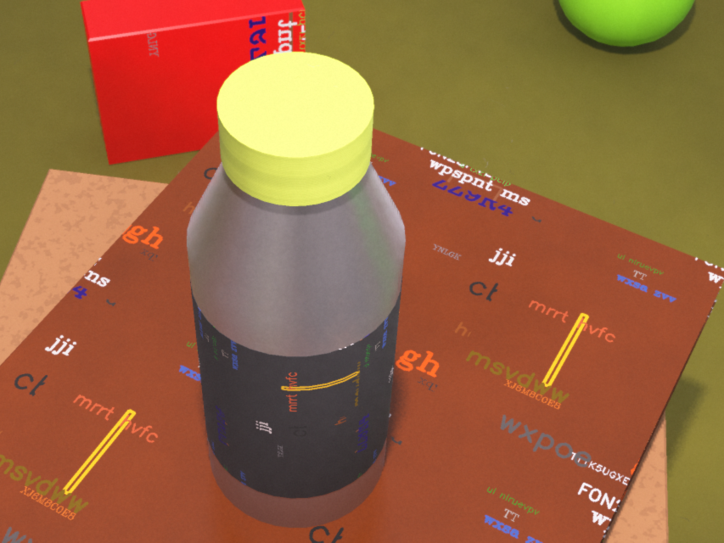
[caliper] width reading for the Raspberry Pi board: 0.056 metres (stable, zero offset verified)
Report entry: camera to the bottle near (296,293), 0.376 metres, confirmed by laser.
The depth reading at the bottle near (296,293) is 0.376 metres.
